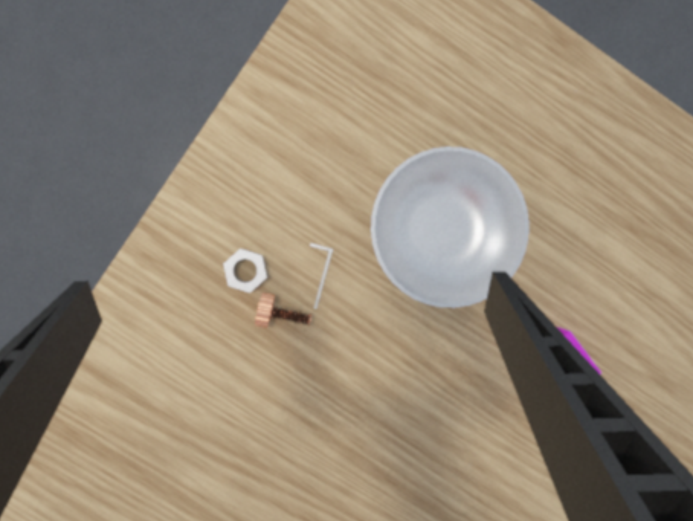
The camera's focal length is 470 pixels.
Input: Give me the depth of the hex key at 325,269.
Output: 41.4 centimeters
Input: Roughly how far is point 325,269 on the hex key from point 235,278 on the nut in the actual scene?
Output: 7.7 centimeters
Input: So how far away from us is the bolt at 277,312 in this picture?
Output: 39.7 centimeters
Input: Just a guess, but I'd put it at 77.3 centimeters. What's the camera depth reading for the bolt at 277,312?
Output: 39.7 centimeters
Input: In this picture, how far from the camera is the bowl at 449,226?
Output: 42.1 centimeters
